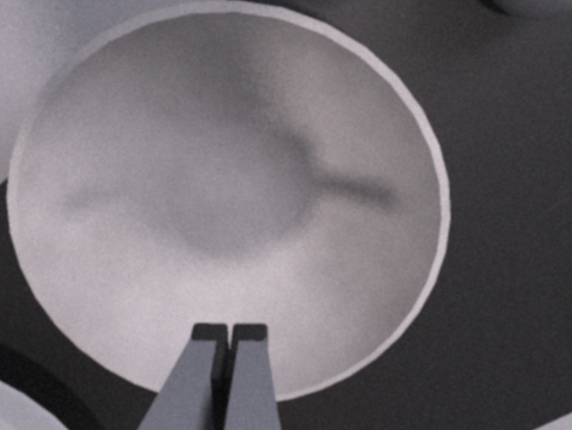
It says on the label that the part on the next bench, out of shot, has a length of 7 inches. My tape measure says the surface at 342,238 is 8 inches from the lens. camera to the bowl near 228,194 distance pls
8 inches
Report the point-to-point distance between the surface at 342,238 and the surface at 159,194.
3 inches
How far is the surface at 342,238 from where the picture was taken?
8 inches
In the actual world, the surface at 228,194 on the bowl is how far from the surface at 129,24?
3 inches
